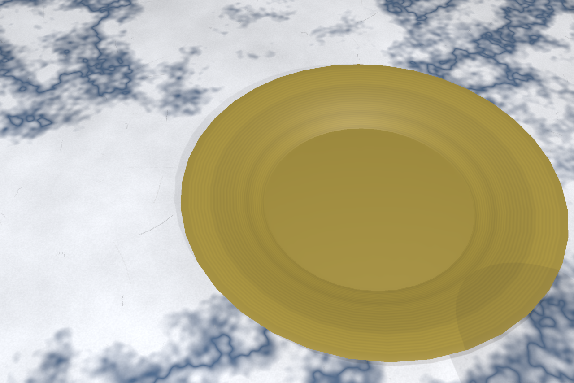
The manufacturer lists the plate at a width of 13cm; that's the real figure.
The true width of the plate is 13cm.
